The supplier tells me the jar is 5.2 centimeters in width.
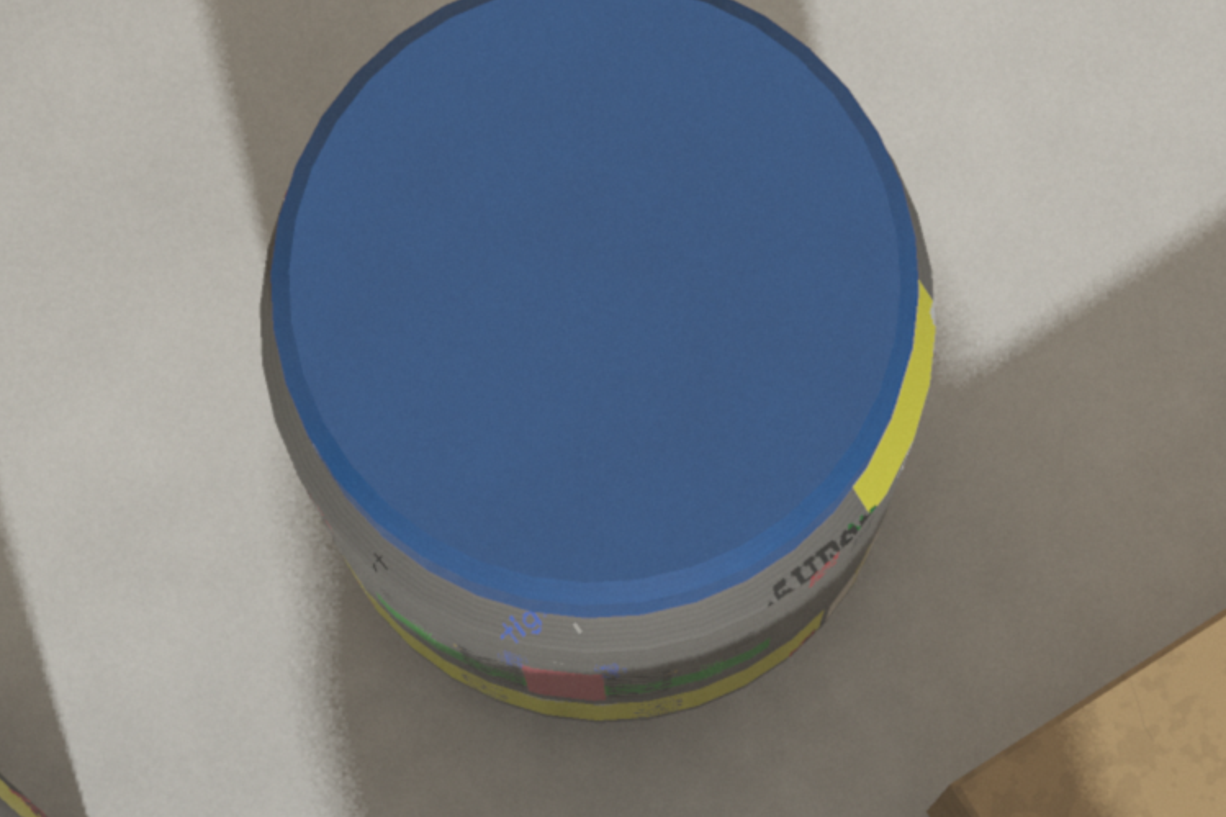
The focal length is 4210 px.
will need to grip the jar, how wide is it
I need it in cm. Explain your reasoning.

Actual span = 5.2 cm (given)
So the width is 5.2 cm.
